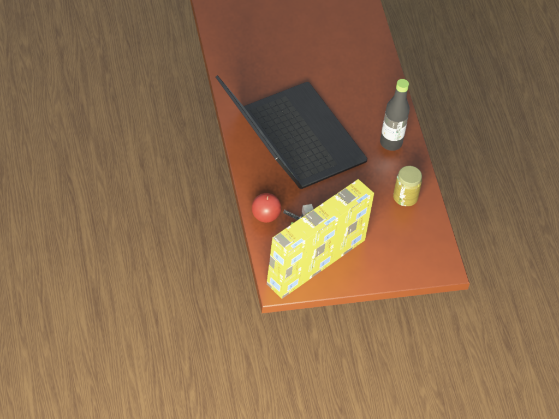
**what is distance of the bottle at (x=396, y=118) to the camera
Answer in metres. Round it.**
Approx. 4.8 meters.

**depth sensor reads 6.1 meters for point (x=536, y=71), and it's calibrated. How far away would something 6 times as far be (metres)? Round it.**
36.6 meters.

